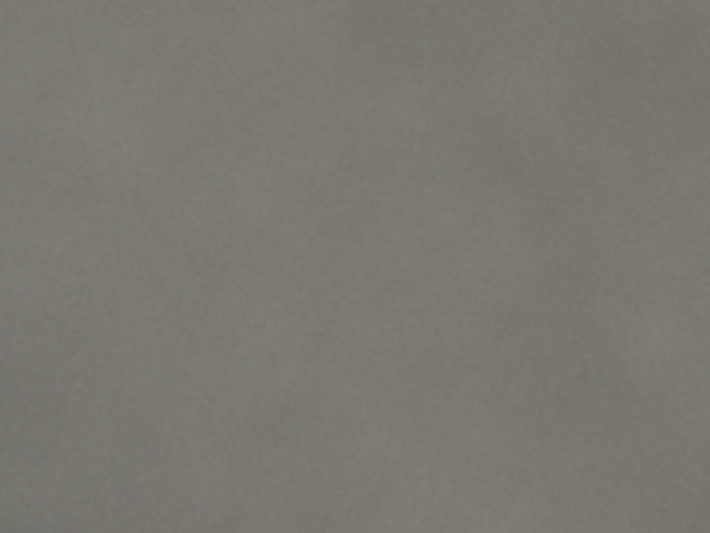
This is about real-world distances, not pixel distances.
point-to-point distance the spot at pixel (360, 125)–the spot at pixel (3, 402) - 0.08 m
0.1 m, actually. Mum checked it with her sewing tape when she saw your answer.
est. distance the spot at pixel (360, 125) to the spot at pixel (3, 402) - 0.1 m
